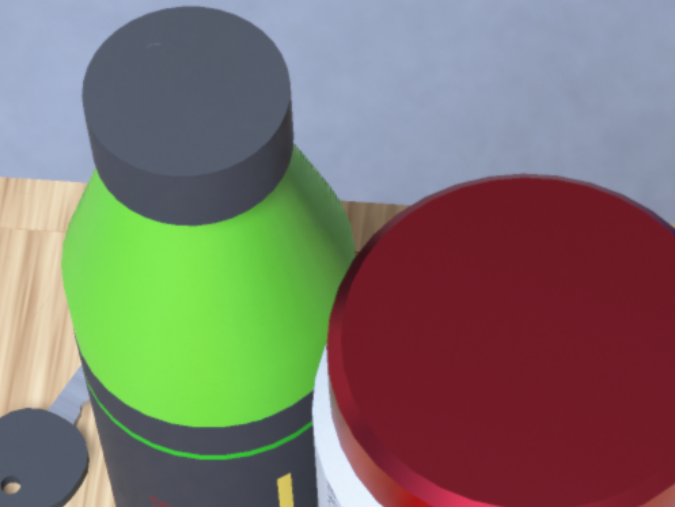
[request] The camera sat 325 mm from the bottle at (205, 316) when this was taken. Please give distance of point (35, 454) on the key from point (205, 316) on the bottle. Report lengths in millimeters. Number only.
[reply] 113
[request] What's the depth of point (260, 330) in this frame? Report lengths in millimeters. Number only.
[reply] 329
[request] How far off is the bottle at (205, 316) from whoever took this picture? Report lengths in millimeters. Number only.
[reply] 325
